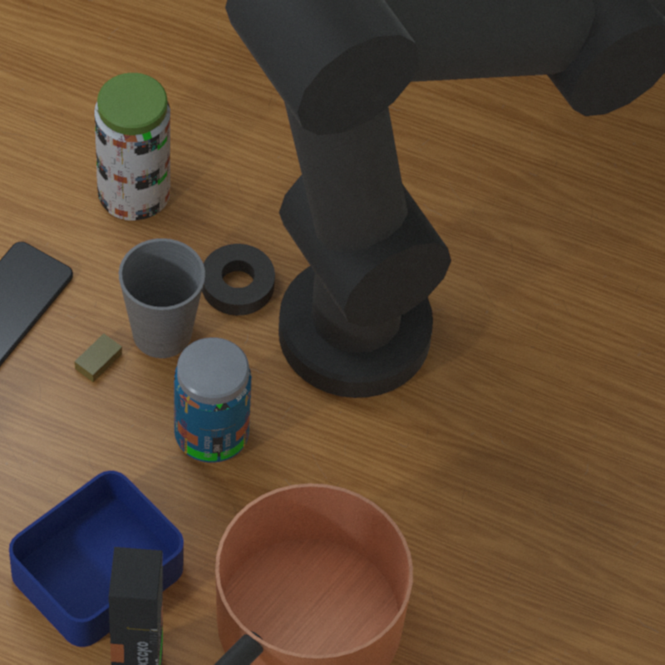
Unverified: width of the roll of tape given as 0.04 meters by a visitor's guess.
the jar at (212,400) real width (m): 0.07
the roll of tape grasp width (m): 0.07
